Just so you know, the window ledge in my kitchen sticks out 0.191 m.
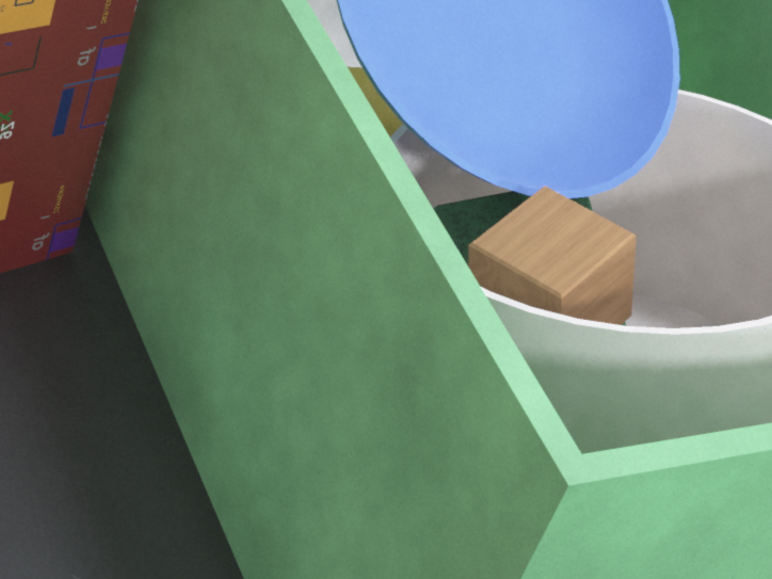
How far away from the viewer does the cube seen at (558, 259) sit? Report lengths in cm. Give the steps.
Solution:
Physical size ≈ 5.0 cm
Opposite edges: (489, 228), (632, 281)
Apparent size = √((632 − 489)² + (281 − 228)²) = 153 px
Focal length ≈ 1770 px
Distance = focal length × physical size ÷ apparent size = 1770 × 5.0 ÷ 153 = 57.8 cm
